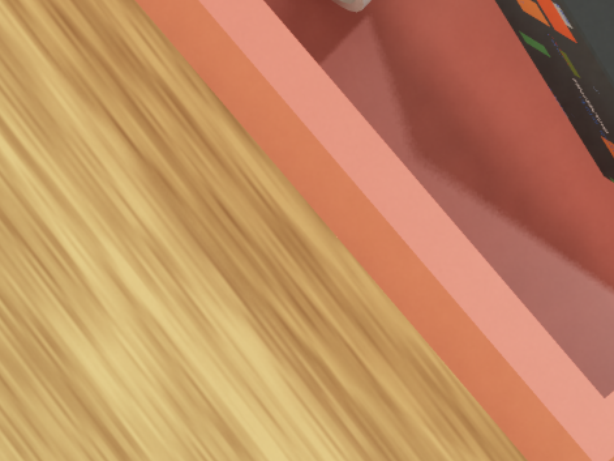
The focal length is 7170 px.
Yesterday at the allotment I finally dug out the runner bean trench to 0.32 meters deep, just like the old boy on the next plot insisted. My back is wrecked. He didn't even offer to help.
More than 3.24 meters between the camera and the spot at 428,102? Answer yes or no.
No.
